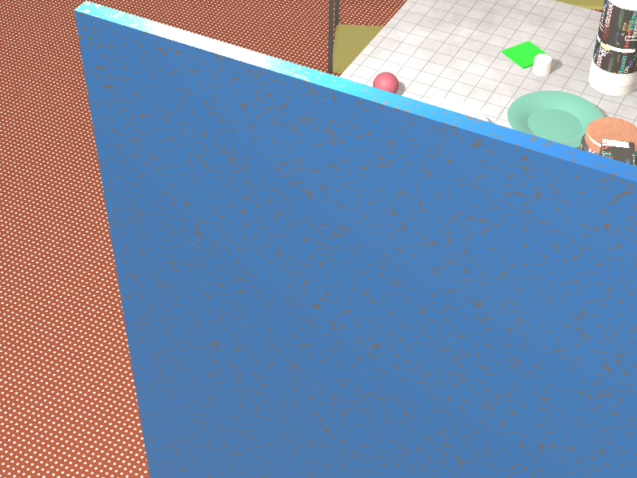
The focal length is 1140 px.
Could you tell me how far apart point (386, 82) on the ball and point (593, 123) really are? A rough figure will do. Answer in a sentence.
The vector from point (386, 82) on the ball to point (593, 123) has a length of 0.4m.

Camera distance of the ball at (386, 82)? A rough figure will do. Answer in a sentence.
The depth of the ball at (386, 82) is 1.7m.

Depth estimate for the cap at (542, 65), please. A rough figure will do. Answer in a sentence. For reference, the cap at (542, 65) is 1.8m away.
The distance between the lens and the cap at (542, 65) is 1.8m.

